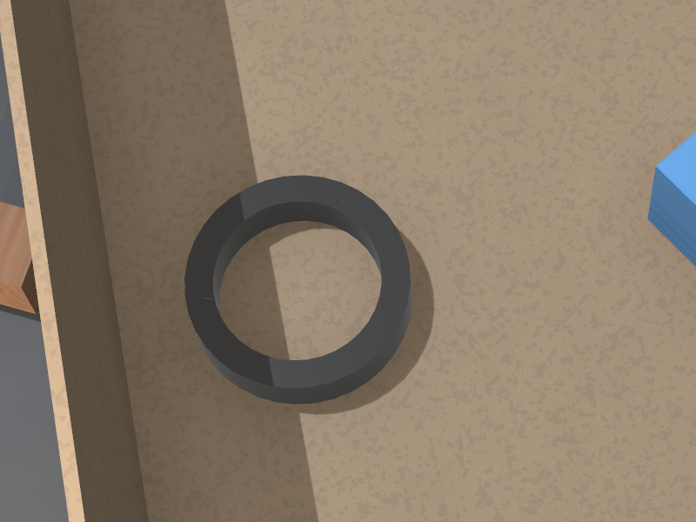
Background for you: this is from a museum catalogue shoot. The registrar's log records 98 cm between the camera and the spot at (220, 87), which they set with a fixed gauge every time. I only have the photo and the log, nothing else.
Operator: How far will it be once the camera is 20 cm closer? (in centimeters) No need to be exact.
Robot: 78 cm
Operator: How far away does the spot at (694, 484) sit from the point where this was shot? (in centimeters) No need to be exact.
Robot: 91 cm
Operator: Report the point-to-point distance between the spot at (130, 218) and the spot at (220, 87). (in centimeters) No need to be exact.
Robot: 7 cm
